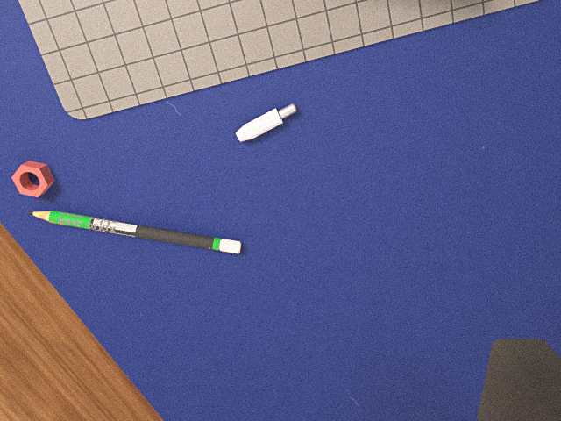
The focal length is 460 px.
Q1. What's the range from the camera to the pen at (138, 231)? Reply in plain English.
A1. The depth of the pen at (138, 231) is 305 mm.

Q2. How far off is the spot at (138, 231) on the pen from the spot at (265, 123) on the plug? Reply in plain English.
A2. The segment joining the spot at (265, 123) on the plug and the spot at (138, 231) on the pen has a length of 110 mm.

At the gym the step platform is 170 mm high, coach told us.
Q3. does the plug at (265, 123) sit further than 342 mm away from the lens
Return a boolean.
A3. False

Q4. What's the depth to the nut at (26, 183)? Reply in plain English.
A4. The nut at (26, 183) is at a depth of 296 mm.

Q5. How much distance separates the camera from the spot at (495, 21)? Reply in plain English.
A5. The z-distance from the camera to the spot at (495, 21) is 265 mm.

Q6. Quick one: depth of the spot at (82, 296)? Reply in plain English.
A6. The distance between the lens and the spot at (82, 296) is 332 mm.

